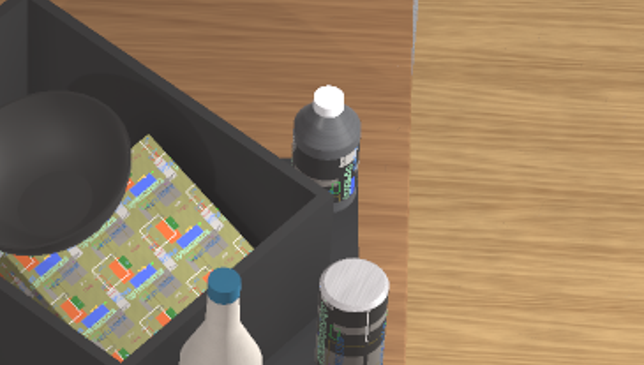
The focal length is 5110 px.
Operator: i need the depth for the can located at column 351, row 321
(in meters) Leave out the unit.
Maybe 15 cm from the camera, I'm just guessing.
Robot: 4.85
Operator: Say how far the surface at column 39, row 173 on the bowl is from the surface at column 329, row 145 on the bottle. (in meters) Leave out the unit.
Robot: 0.29
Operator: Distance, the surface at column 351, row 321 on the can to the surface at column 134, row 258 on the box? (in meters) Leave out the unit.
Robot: 0.22
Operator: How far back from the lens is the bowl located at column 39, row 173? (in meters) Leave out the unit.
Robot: 4.91
